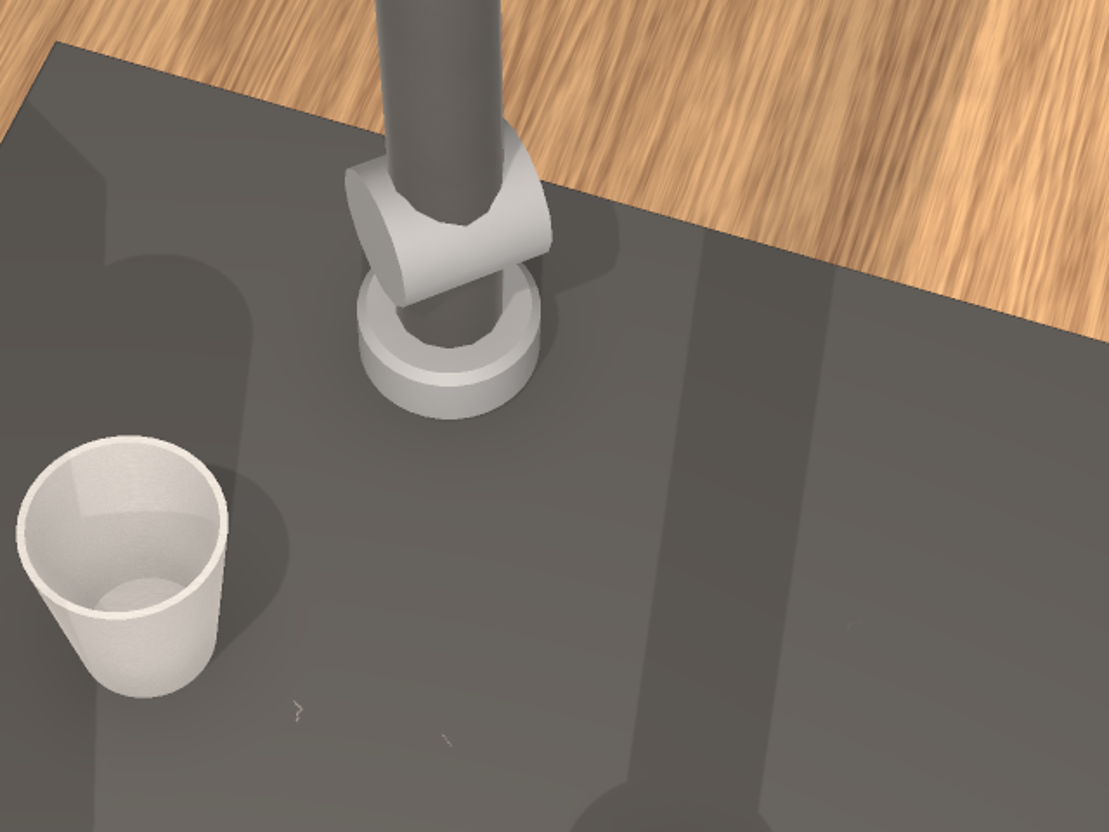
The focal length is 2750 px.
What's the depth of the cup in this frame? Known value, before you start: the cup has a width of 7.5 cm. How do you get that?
Real size ≈ 7.5 cm, as given
Endpoints: (53, 614), (226, 505)
Size in pixels = √((226 − 53)² + (614 − 505)²) = 204 px
Depth = focal length × real size ÷ size in pixels = 2750 × 7.5 ÷ 204 = 101.1 cm
